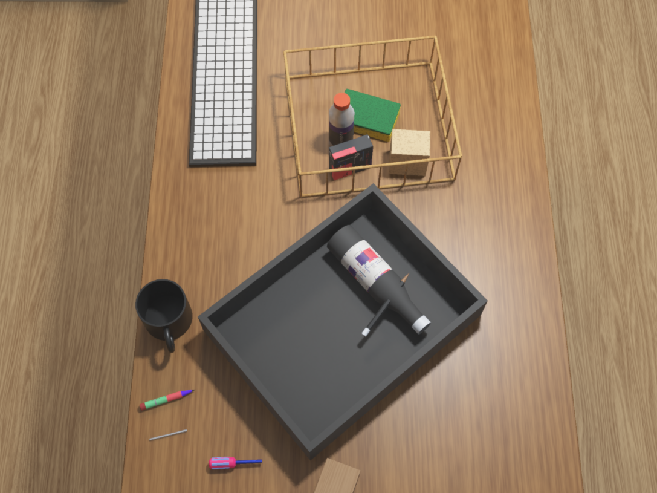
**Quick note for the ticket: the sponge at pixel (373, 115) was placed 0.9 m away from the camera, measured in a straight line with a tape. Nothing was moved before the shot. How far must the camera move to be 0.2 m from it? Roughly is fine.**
It works out to 0.7 m.

